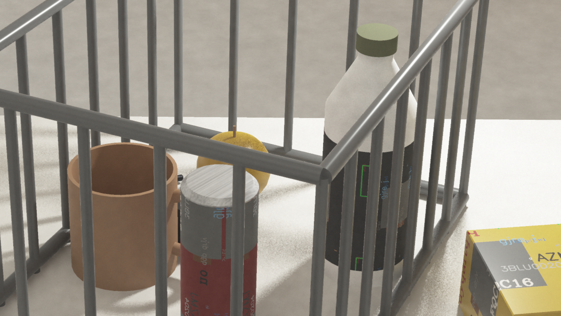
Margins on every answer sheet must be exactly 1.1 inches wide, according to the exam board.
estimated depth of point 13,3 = 123.1 inches
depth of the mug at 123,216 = 41.3 inches
